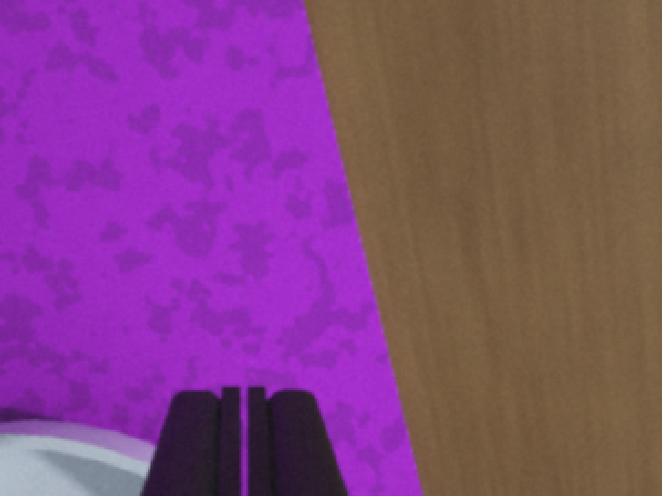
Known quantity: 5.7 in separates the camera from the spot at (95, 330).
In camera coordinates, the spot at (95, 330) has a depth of 5.7 in.
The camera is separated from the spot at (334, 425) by 6 in.
